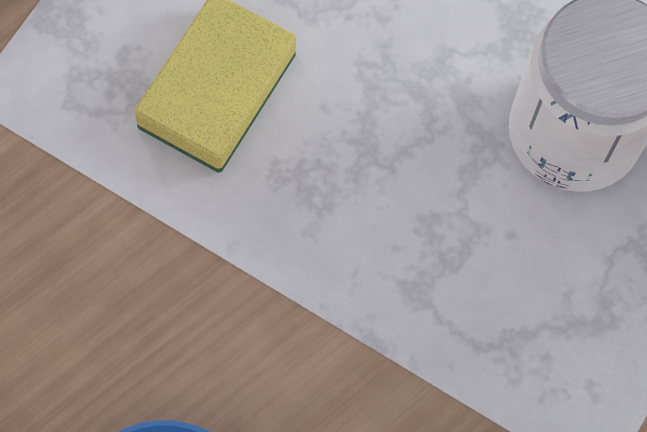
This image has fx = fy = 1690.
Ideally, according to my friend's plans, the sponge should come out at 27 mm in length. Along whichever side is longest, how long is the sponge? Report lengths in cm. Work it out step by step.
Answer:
Depth ≈ 101.2 cm
Endpoints: (173, 148), (257, 15)
Apparent size = sqrt((257 - 173)^2 + (148 - 15)^2) = 157 px
Physical size = depth * apparent size / focal length = 101.2 * 157 / 1690 = 9.4 cm
